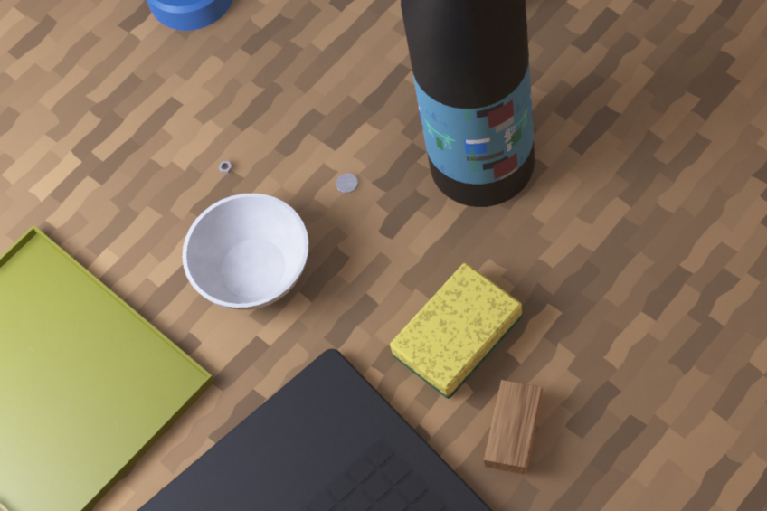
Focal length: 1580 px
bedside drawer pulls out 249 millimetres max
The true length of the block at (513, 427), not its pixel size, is 68 millimetres.
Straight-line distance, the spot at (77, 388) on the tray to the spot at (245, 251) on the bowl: 171 millimetres.
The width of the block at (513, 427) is 33 millimetres.
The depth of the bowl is 1287 millimetres.
